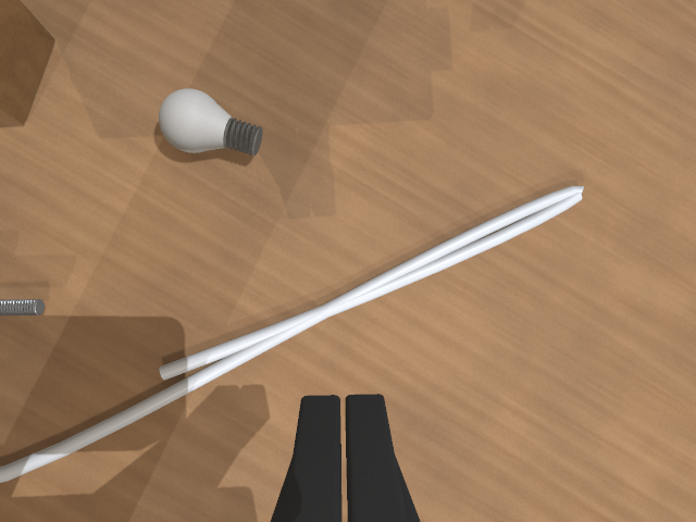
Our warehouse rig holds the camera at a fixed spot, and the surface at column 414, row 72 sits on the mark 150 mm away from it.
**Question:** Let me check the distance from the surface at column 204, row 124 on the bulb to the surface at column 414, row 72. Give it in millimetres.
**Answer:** 73

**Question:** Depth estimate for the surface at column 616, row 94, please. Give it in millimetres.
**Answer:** 157

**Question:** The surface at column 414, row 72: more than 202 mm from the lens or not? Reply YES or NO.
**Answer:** NO

